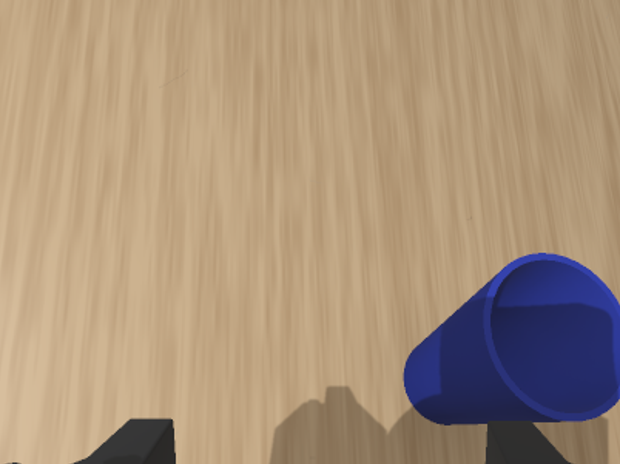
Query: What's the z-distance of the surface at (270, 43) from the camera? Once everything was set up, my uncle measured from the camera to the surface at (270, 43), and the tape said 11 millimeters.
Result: It looks closer to 381 millimeters, so I'd double-check that 11 millimeters.
